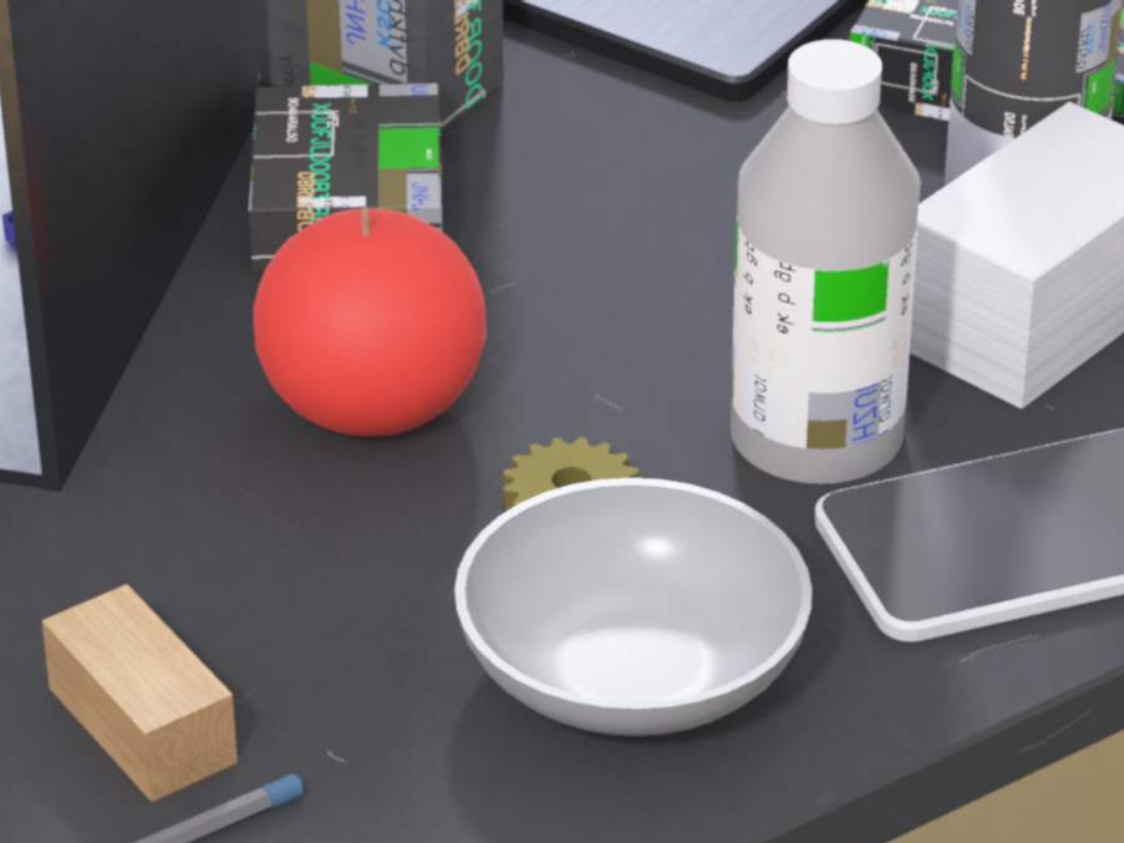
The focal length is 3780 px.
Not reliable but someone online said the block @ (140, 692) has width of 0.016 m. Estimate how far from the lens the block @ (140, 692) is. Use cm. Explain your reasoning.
True size ≈ 4.1 cm
Edges: (92, 734), (187, 649)
Size in the image = √((187 - 92)² + (734 - 649)²) = 127 px
Distance from the camera = focal length · true size / size in the image = 3780 · 4.1 / 127 = 122.0 cm
